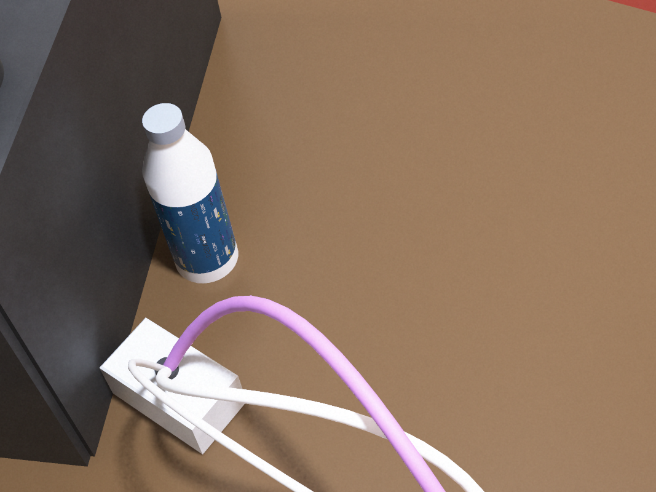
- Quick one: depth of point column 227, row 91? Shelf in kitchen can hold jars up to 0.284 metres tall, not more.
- It's roughly 1.077 metres from the lens.
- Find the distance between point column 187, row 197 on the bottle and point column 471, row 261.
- The distance is about 0.248 metres.
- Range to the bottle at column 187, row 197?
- That's 0.852 metres.
